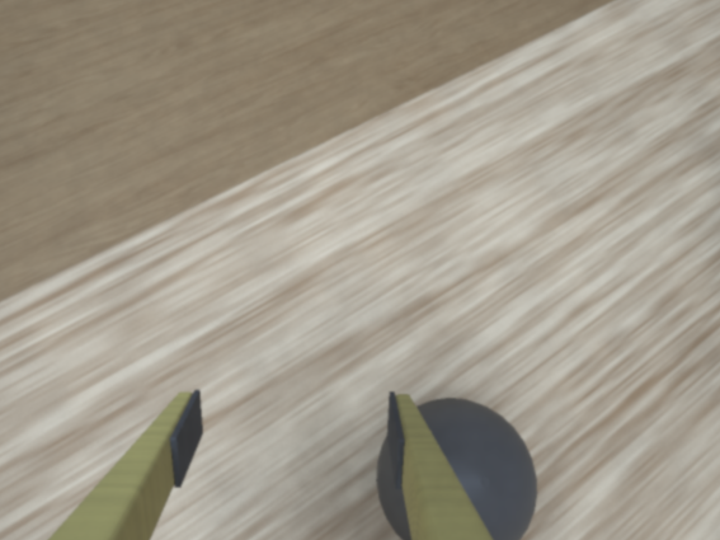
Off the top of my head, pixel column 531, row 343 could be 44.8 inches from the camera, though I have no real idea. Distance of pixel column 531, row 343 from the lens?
11.1 inches
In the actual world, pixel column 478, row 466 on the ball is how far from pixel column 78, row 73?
59.2 inches
